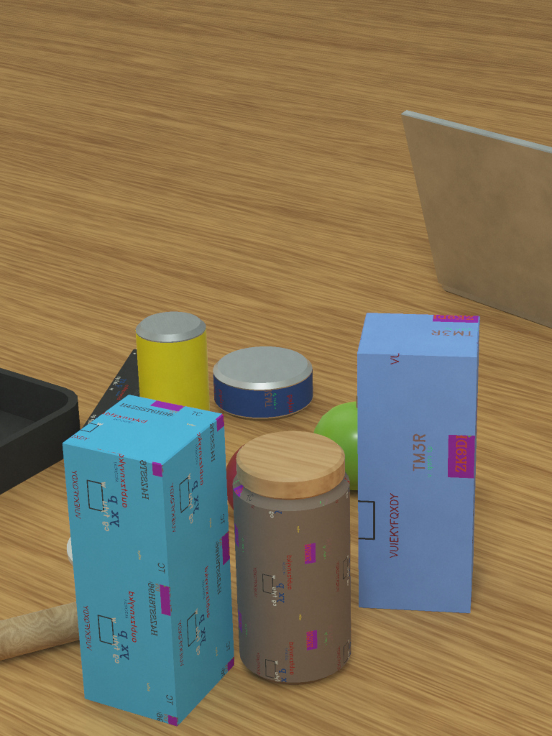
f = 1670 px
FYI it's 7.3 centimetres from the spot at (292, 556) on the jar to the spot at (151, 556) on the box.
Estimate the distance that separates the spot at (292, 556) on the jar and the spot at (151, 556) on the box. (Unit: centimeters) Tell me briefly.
No need to estimate: it's 7.3 centimetres.
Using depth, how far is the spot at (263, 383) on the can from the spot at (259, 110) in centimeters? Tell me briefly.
78.9 centimetres
